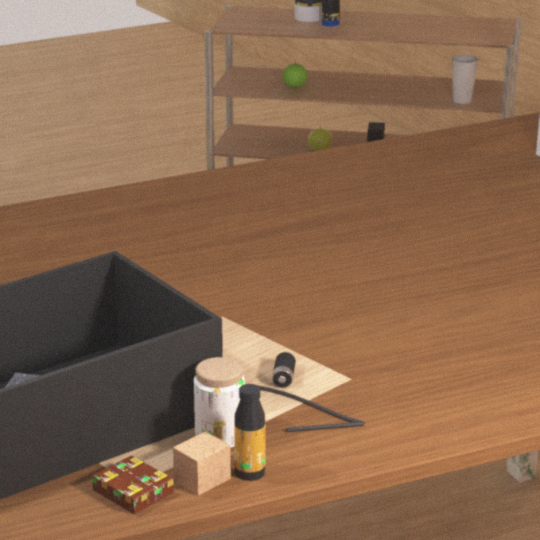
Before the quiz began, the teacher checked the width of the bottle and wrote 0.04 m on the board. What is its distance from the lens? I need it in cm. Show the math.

Physical span = 4.0 cm (from the question)
Edges: (234, 432), (265, 432)
Span in the image = 265 - 234 = 31 px
Focal length ≈ 1540 px
Distance from the camera = focal length · physical span / span in the image = 1540 · 4.0 / 31 = 198.7 cm
